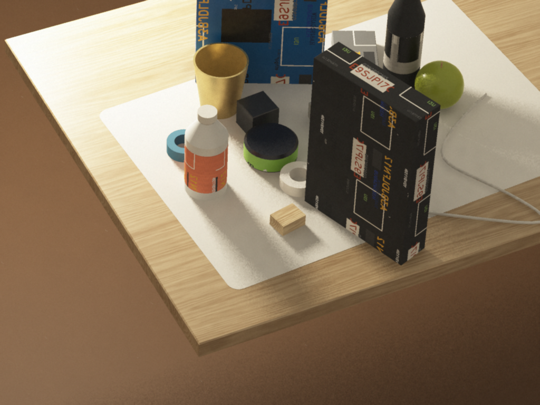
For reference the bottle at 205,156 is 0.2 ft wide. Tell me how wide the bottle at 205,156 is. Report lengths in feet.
0.2 ft.

